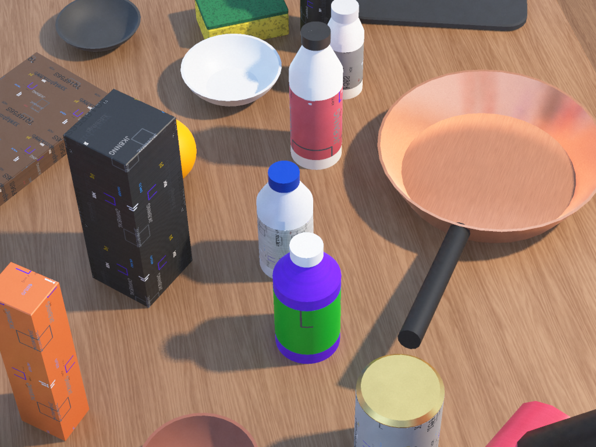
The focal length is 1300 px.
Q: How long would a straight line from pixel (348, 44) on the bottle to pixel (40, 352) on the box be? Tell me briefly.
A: From pixel (348, 44) on the bottle to pixel (40, 352) on the box it is 20.8 inches.
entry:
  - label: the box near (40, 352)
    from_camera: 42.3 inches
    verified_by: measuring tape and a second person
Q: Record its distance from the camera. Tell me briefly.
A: The distance between the lens and the box near (40, 352) is 42.3 inches.
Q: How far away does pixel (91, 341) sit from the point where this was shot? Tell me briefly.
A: In camera coordinates, pixel (91, 341) has a depth of 49.2 inches.
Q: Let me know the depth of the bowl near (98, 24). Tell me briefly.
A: The bowl near (98, 24) has a depth from the camera of 61.5 inches.
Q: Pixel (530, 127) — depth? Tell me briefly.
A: Pixel (530, 127) has a depth from the camera of 56.4 inches.
